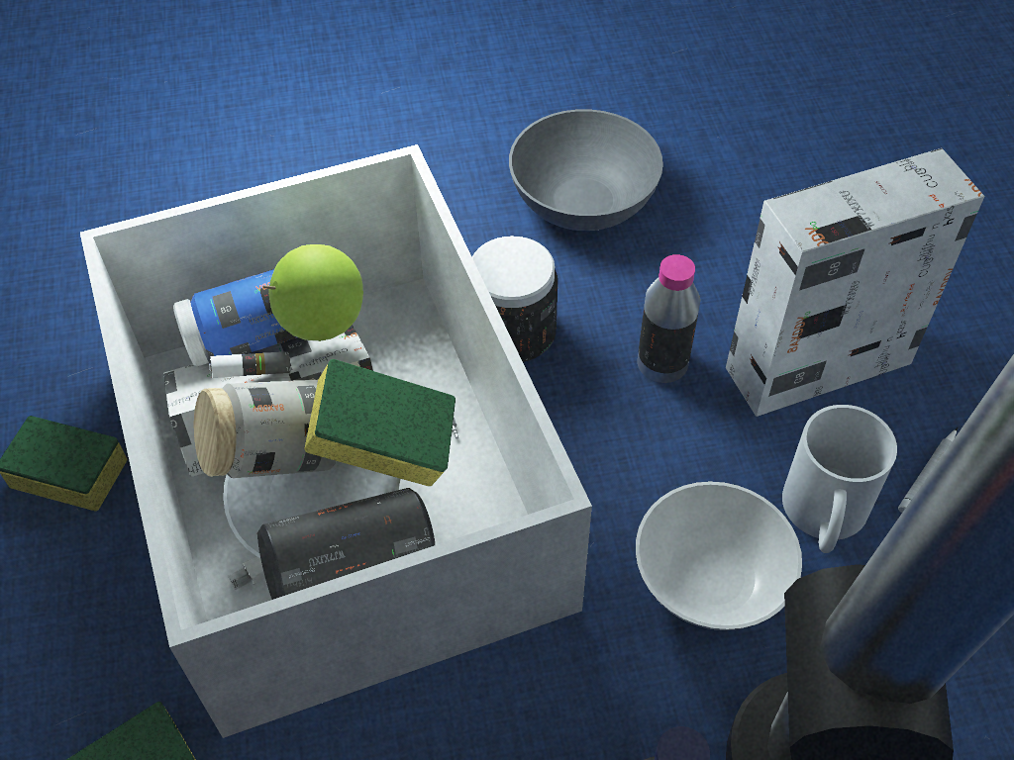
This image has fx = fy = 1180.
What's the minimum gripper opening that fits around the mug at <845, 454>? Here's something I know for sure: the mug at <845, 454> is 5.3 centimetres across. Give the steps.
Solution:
Physical size ≈ 5.3 cm (your figure)
No estimate is needed, so the answer is 5.3 cm.
